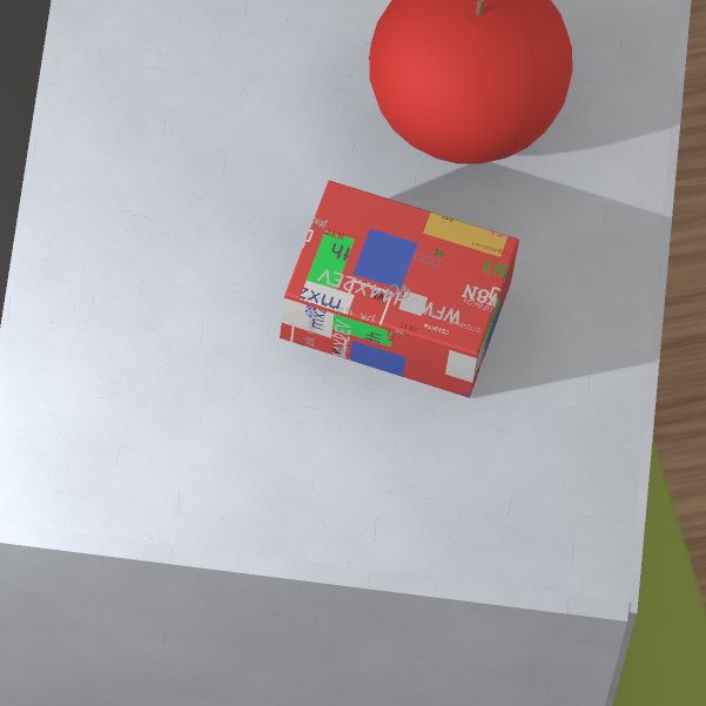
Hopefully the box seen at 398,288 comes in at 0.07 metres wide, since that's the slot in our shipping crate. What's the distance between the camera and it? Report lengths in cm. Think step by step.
True size: about 8.2 cm
Endpoints: (300, 257), (497, 319)
Size in the image = sqrt((497 - 300)^2 + (319 - 257)^2) = 207 px
Focal length: about 5210 px
Depth = focal length * true size / size in the image = 5210 * 8.2 / 207 = 206.4 cm
